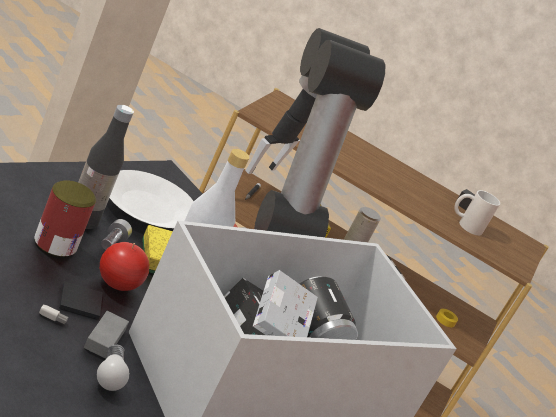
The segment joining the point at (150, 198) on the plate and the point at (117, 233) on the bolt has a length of 0.21 m.
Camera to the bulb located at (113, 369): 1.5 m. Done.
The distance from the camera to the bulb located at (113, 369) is 1.5 m.
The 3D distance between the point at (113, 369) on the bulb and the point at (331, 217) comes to 2.99 m.
